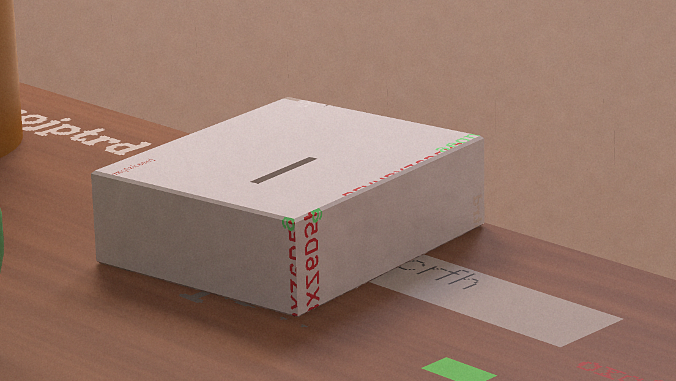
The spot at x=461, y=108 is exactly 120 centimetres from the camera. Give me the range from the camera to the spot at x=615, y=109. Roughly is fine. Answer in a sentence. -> The distance between the lens and the spot at x=615, y=109 is 112 centimetres.
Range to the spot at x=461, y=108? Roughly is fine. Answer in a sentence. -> The spot at x=461, y=108 has a depth from the camera of 120 centimetres.
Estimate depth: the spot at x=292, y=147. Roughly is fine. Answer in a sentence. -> The camera is separated from the spot at x=292, y=147 by 76 centimetres.
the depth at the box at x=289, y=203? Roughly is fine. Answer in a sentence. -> The camera sees the box at x=289, y=203 at a depth of 70 centimetres.
